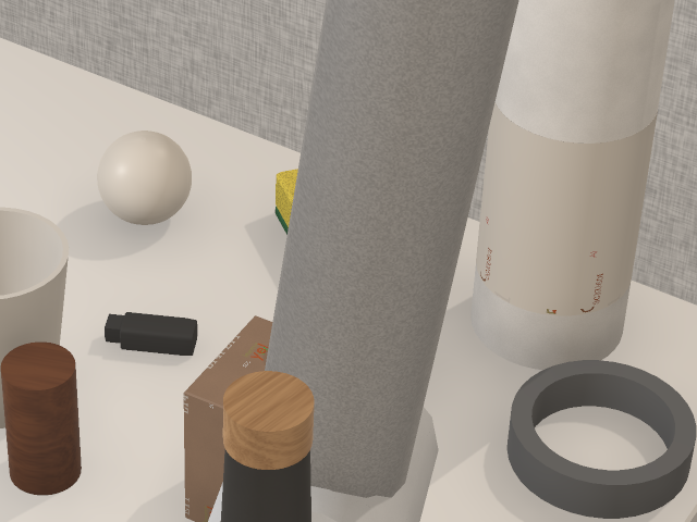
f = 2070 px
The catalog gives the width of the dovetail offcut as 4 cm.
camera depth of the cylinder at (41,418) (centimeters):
103.3
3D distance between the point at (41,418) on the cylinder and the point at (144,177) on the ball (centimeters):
22.3
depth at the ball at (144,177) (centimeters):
121.3
